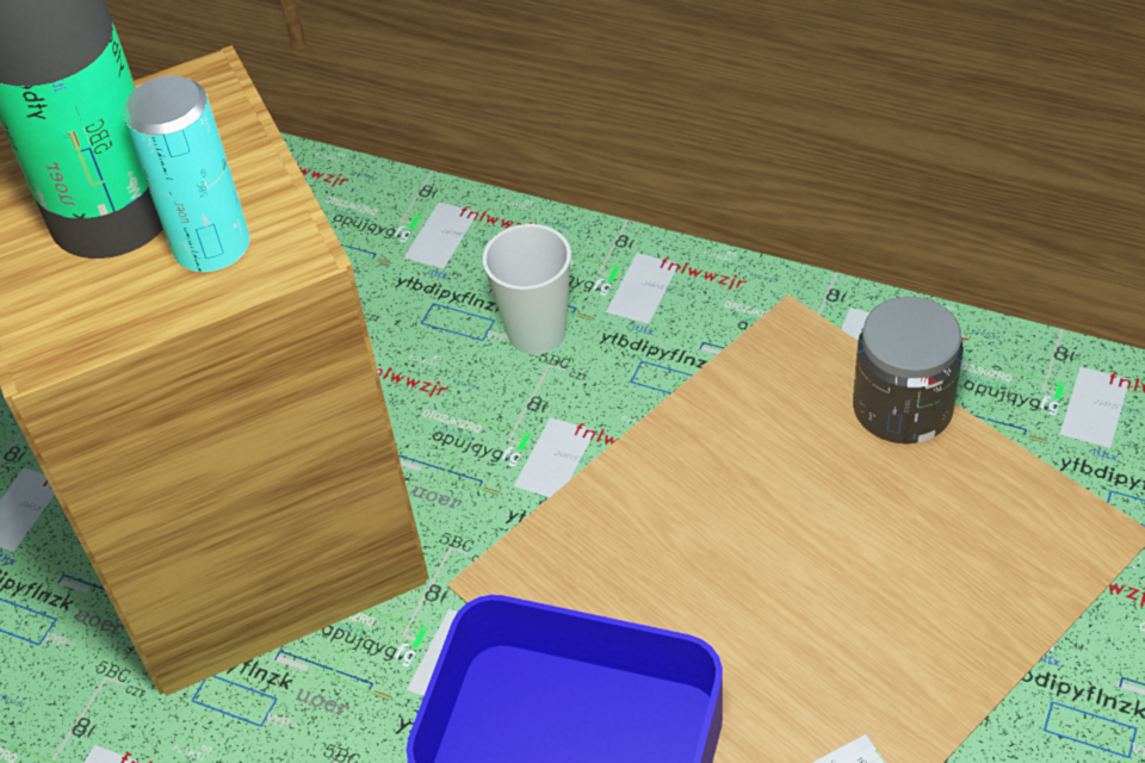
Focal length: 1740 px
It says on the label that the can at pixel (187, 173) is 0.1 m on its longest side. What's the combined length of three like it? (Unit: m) 0.3 metres.
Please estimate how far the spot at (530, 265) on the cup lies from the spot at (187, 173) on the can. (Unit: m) Roughly 0.402 metres.
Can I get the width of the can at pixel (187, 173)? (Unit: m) Roughly 0.038 metres.
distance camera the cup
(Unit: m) Roughly 1.174 metres.
